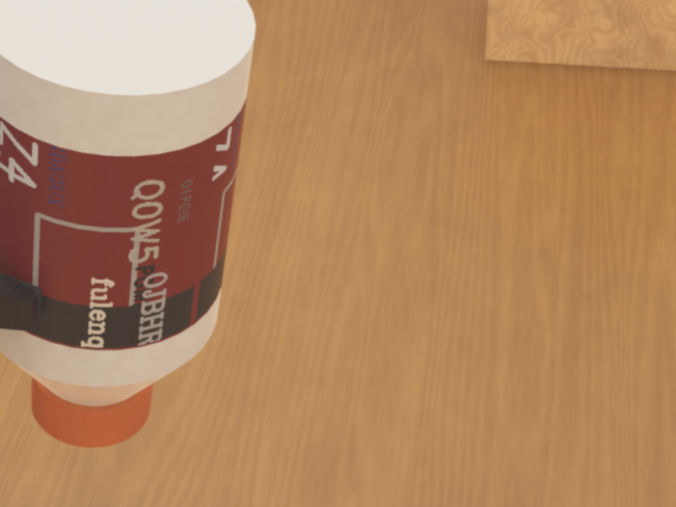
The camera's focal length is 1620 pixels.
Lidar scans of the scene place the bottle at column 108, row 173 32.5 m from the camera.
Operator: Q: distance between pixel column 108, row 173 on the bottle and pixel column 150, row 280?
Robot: 3.2 centimetres.
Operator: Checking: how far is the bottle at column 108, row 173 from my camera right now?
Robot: That 32.5 m doesn't fit this picture. I'd estimate 32.5 centimetres.
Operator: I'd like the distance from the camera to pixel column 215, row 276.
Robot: 36.7 centimetres.
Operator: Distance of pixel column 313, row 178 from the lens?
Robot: 171.7 centimetres.
